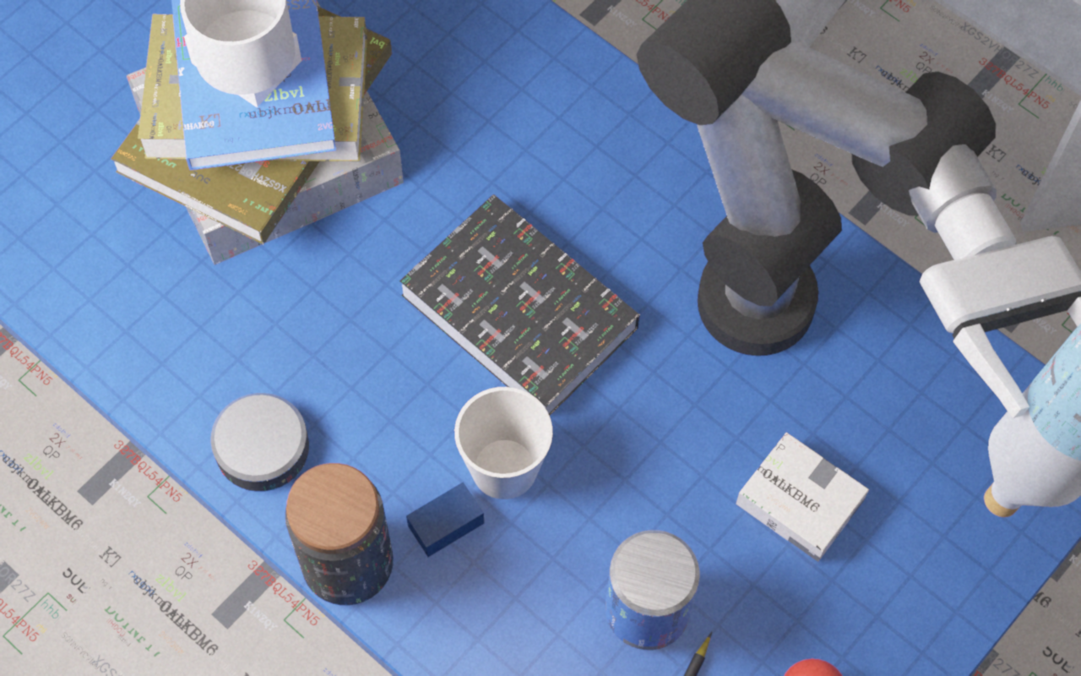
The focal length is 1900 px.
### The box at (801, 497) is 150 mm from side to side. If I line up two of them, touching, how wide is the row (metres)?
0.3

